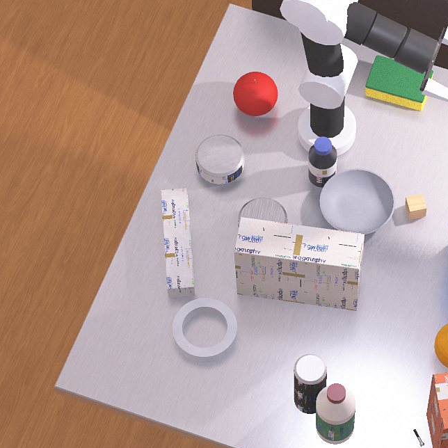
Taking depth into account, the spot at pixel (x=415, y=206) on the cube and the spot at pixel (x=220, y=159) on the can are 0.35 metres apart.
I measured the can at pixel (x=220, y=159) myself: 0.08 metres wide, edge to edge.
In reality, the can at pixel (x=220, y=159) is 0.08 metres wide.
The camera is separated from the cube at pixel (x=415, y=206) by 3.09 metres.
